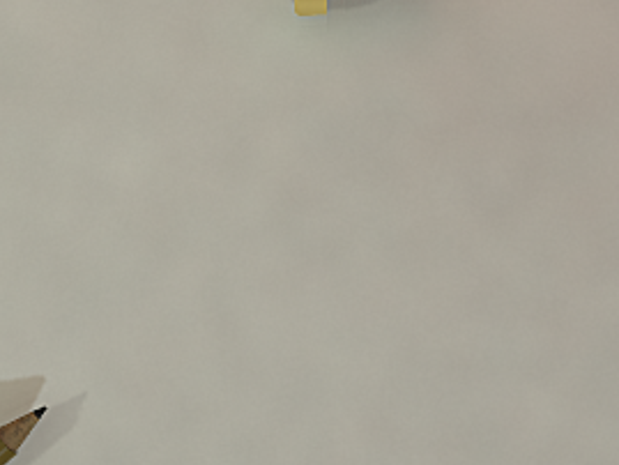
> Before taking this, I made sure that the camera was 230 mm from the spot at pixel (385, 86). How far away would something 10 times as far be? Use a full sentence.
It works out to 2300 mm.
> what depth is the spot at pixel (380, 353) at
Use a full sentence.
The depth at the spot at pixel (380, 353) is 212 mm.
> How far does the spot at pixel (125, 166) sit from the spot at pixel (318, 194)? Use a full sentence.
The vector from the spot at pixel (318, 194) to the spot at pixel (125, 166) has a length of 44 mm.
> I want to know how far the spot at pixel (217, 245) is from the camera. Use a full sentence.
The distance between the lens and the spot at pixel (217, 245) is 220 mm.
